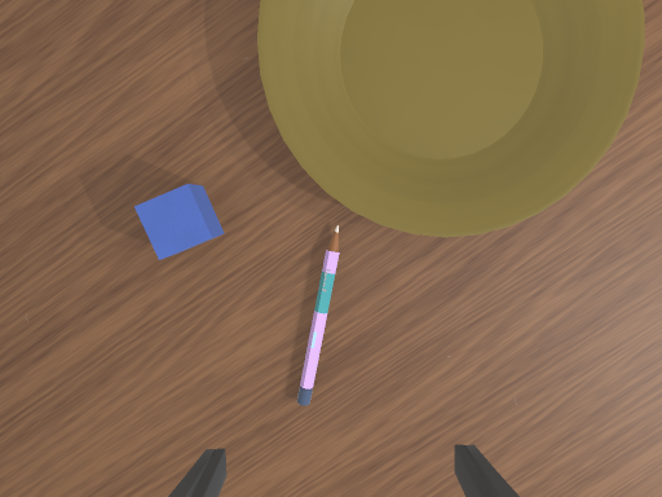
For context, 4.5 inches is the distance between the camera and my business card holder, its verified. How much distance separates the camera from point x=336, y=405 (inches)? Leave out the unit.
10.6

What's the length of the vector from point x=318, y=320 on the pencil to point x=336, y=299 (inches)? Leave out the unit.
0.6

